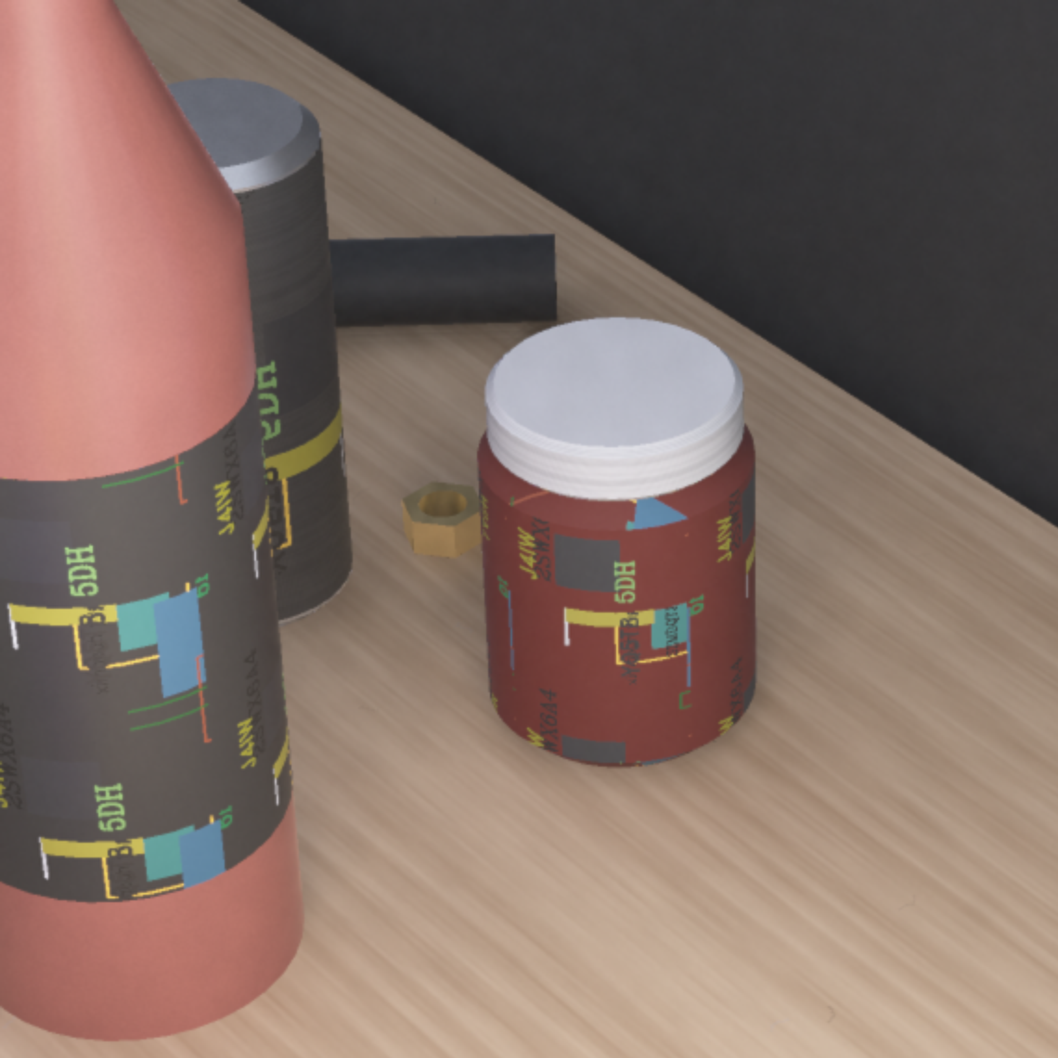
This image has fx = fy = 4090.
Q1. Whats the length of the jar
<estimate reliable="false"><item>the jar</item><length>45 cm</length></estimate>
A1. 10.8 cm

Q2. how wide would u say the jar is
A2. 6.5 cm

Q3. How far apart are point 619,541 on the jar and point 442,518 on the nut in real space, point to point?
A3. 12.6 cm

